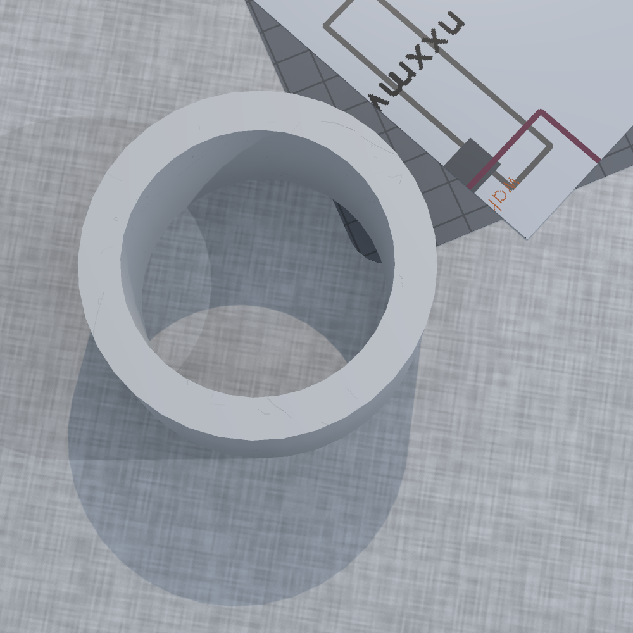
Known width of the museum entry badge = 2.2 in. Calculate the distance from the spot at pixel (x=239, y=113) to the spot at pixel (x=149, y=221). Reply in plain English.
Close to 1.8 in.
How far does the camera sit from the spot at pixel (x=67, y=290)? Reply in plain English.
That's 17.6 in.
